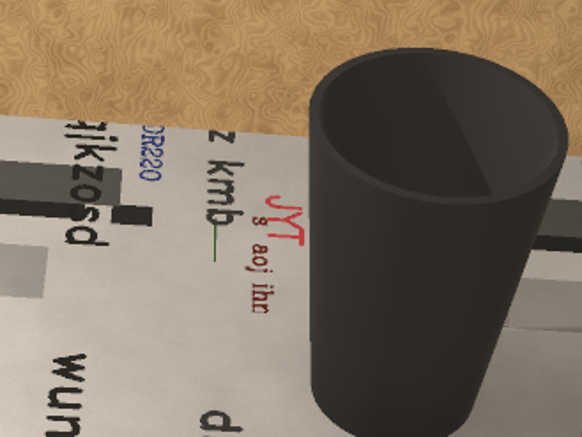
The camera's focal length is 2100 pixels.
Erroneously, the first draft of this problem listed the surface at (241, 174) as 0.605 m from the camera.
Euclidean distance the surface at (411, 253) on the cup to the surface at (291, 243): 0.136 m
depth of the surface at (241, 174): 0.745 m
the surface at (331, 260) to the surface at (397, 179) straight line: 0.054 m
